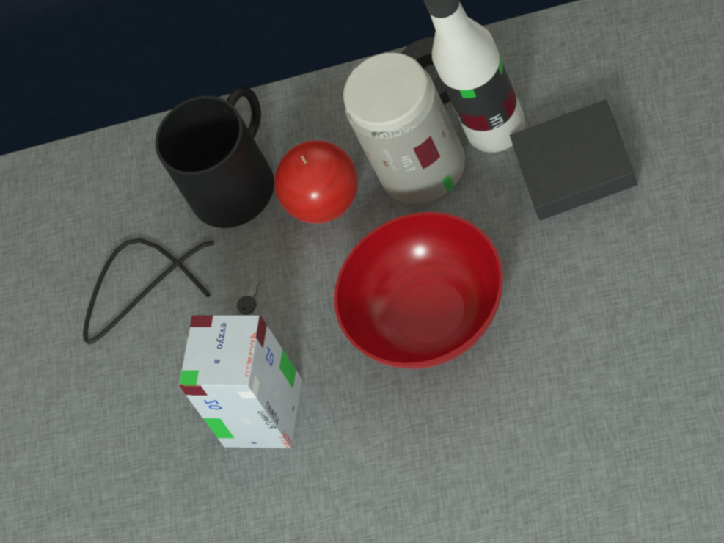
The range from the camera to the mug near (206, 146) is 8.7 feet.
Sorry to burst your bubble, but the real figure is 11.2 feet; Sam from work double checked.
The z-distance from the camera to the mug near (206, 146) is 11.2 feet.
